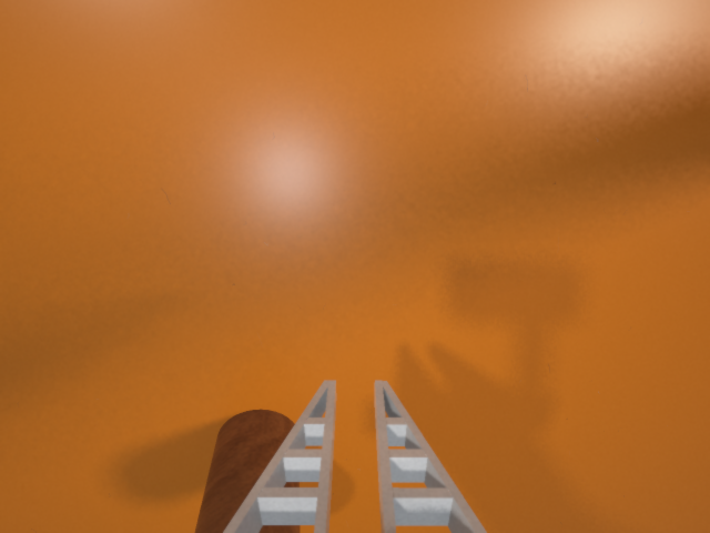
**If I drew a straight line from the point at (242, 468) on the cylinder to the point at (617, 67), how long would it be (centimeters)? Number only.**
25.3

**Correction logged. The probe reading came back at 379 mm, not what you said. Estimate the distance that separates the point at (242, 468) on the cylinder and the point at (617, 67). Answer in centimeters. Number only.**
37.9

